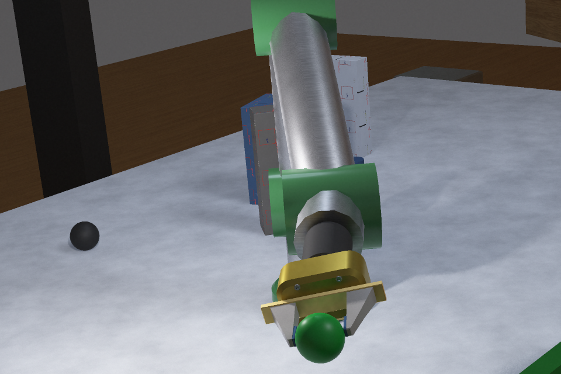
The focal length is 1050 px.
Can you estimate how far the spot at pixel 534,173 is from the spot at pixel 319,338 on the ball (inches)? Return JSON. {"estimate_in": 40.4}
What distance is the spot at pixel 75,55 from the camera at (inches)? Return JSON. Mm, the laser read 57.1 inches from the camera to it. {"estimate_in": 57.1}
